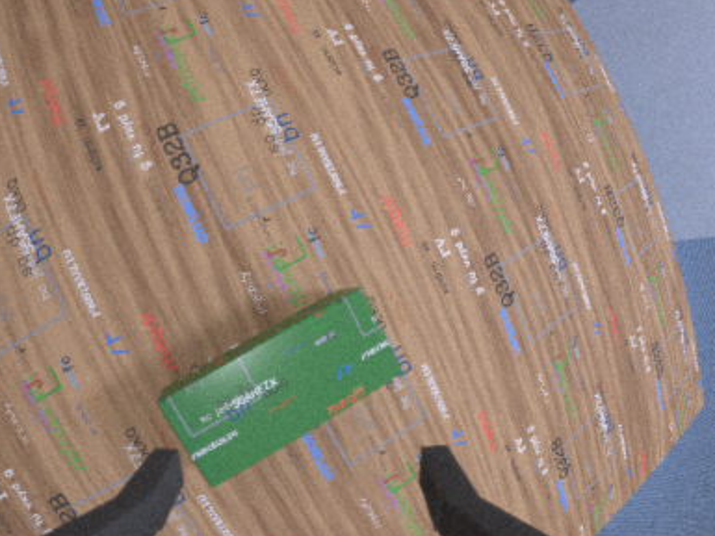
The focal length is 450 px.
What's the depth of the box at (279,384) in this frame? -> 23.4 cm
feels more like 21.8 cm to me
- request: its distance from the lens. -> 23.4 cm
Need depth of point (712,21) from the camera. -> 85.4 cm
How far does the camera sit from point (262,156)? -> 28.7 cm
